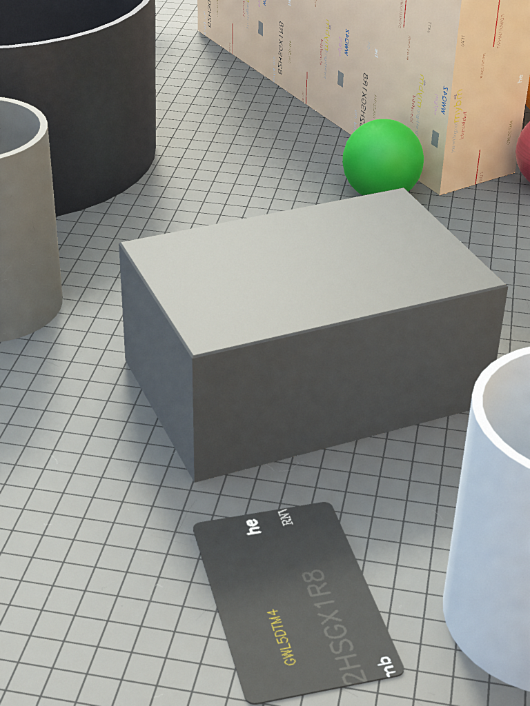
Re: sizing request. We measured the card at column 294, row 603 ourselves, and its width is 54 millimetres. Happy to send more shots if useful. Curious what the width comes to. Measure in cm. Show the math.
Real span = 5.4 cm (from the question)
Answer: 5.4 cm
